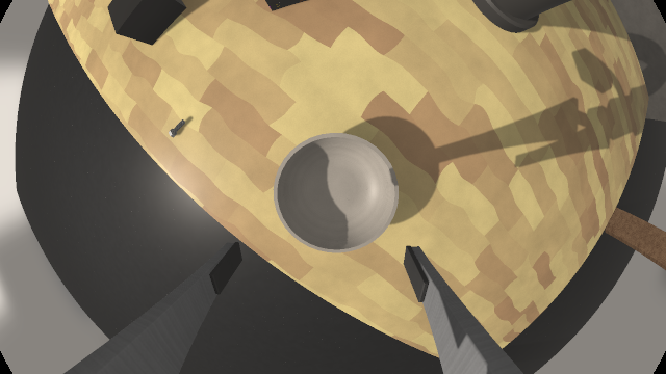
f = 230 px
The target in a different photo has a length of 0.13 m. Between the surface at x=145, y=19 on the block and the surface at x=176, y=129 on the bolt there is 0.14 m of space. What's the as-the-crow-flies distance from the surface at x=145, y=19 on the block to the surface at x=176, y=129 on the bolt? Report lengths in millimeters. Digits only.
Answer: 140
